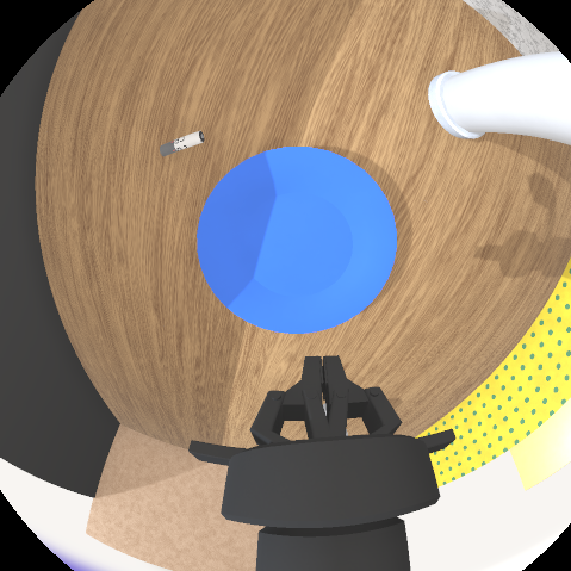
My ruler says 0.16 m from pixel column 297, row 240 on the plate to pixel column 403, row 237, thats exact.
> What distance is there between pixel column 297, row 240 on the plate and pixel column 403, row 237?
0.16 m.
